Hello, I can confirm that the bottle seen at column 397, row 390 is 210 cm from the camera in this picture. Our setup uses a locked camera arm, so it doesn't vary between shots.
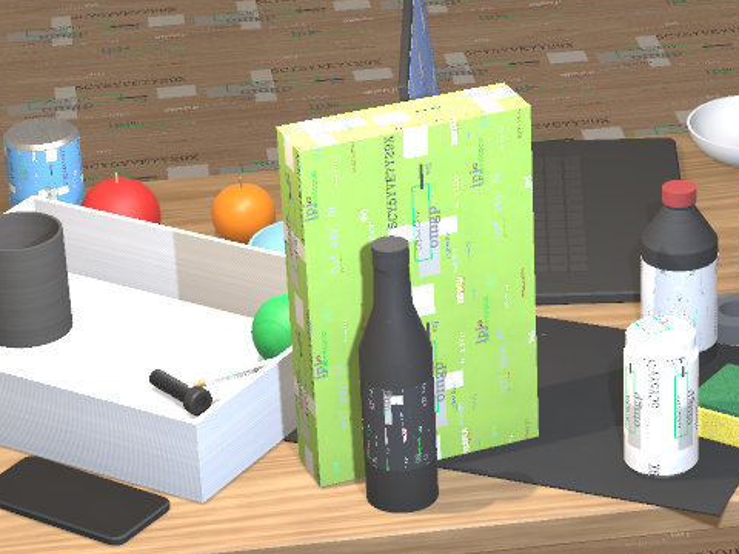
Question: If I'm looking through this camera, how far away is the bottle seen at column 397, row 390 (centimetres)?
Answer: 210 cm

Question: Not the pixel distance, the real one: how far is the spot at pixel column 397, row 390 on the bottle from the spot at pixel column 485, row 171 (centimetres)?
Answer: 17 cm

